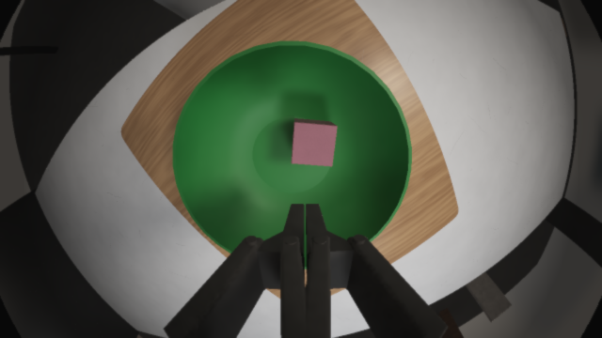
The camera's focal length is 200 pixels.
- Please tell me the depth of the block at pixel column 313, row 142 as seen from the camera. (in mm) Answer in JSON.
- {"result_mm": 150}
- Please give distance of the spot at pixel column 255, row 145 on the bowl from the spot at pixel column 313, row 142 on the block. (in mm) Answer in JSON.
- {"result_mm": 62}
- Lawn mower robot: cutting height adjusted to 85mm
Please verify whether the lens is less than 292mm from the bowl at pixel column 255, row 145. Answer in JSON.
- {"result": true}
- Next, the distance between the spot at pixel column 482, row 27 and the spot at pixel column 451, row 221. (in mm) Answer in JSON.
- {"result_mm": 271}
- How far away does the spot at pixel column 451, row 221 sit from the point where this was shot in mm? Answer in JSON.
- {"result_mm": 228}
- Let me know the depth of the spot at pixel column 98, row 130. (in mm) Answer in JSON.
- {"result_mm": 172}
